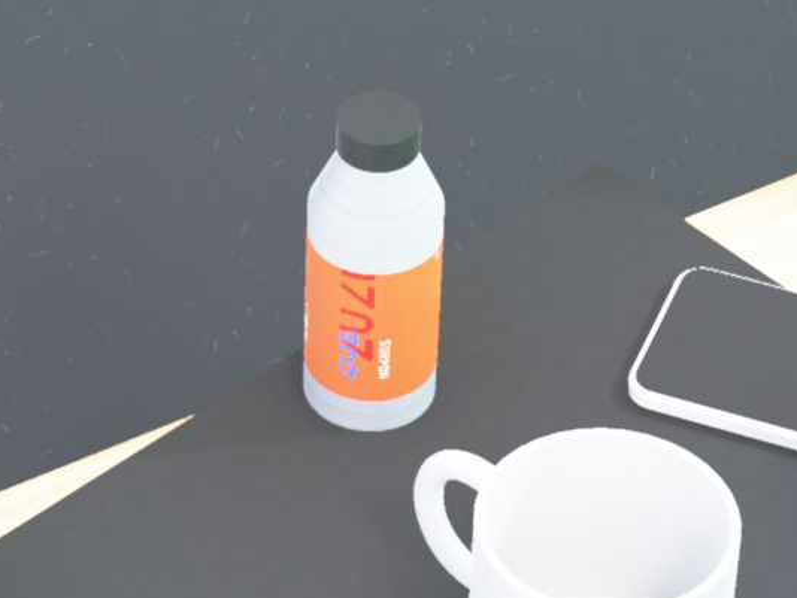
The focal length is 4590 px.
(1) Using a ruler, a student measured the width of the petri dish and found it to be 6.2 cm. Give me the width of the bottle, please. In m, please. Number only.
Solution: 0.05
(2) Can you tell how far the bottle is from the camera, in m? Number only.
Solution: 1.63
